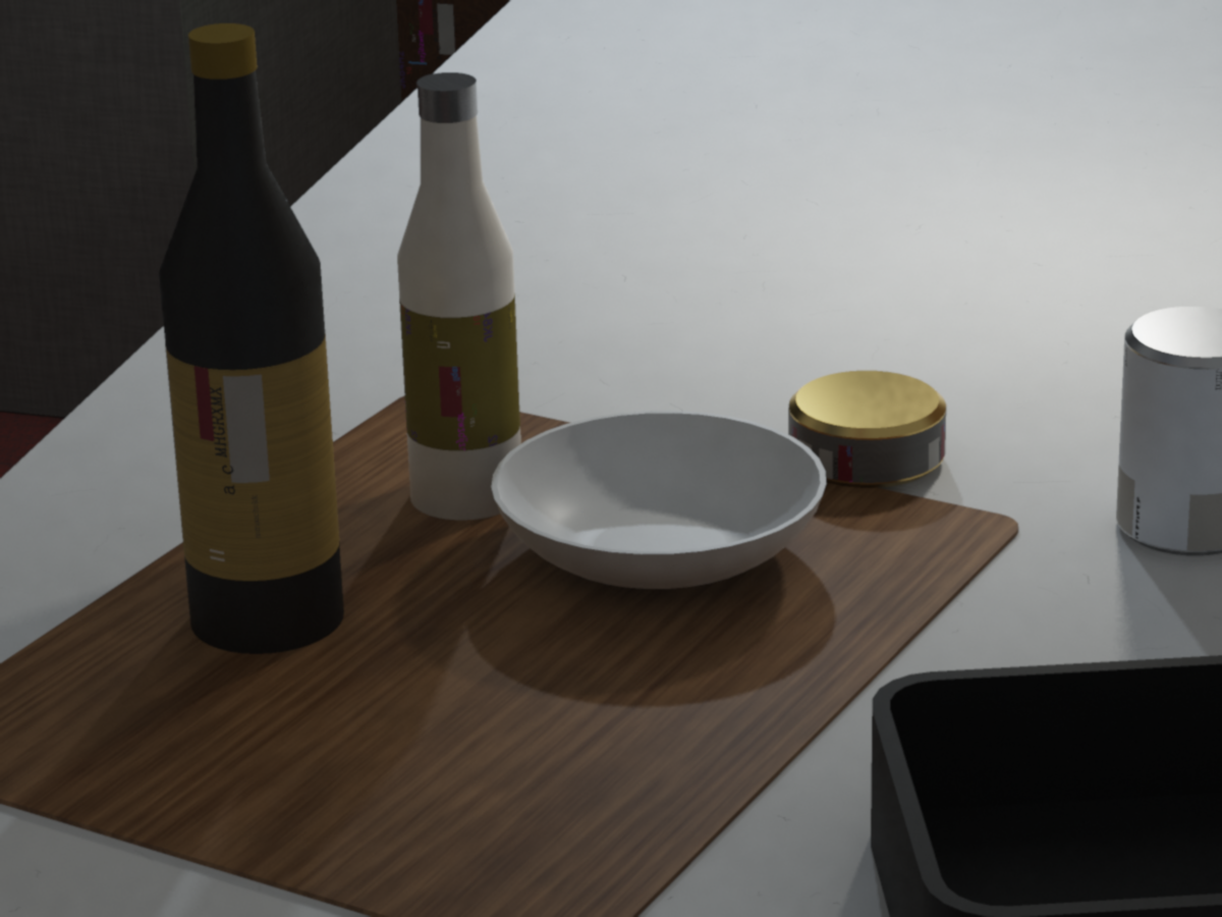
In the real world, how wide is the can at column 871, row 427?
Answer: The can at column 871, row 427: about 8 centimetres.
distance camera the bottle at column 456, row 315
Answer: Roughly 164 centimetres.
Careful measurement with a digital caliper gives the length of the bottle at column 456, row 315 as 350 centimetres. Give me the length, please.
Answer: 350 centimetres can't be right. It looks like about 24 centimetres.
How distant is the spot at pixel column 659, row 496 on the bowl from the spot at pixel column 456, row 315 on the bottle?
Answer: ~15 centimetres
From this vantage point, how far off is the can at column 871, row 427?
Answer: Its depth is about 169 centimetres.
